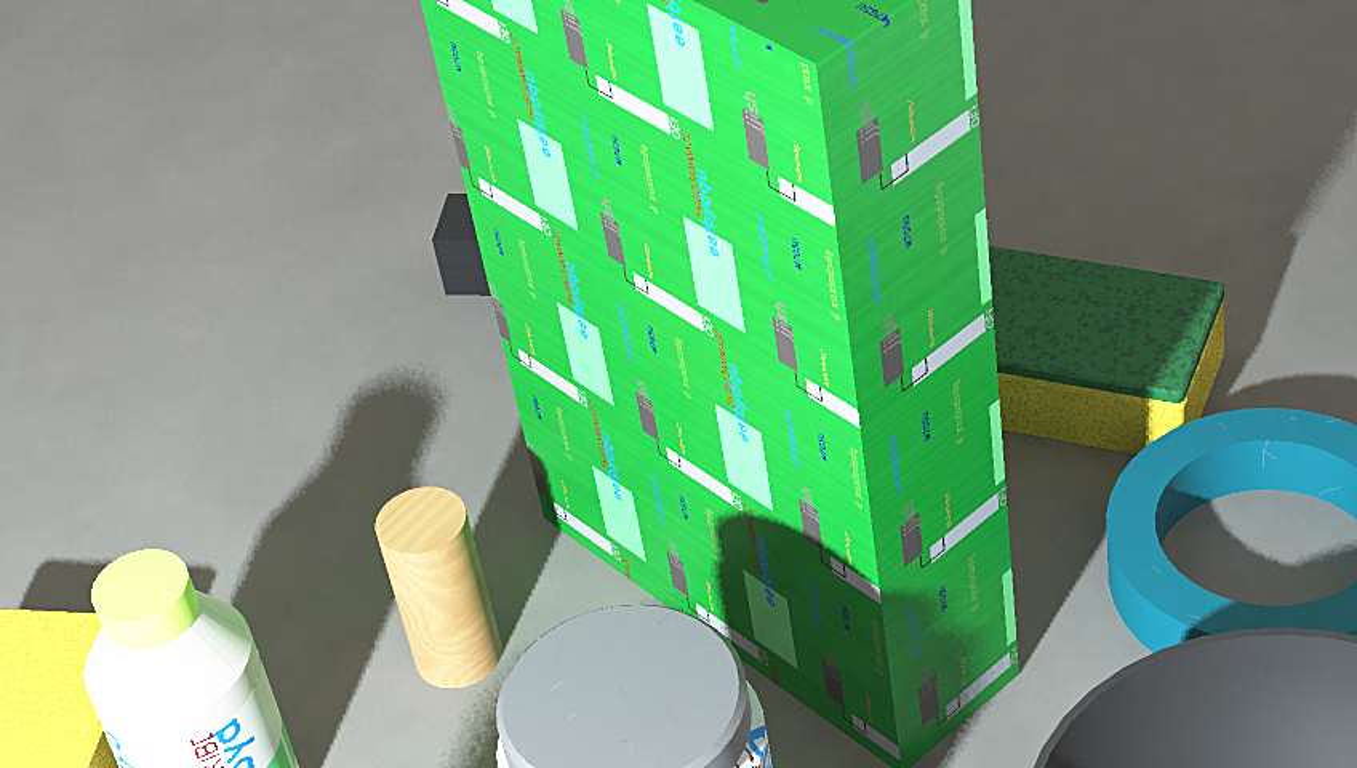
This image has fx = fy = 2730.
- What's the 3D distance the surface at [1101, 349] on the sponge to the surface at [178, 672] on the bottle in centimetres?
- 34.3 centimetres.
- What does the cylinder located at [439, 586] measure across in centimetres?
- 2.9 centimetres.
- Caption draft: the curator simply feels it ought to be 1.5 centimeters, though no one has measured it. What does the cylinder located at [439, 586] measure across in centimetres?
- 2.9 centimetres.
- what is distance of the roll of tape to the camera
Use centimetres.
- 94.2 centimetres.
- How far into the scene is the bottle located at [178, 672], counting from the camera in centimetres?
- 83.7 centimetres.
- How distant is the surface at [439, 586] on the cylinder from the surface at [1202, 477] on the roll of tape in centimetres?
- 26.5 centimetres.
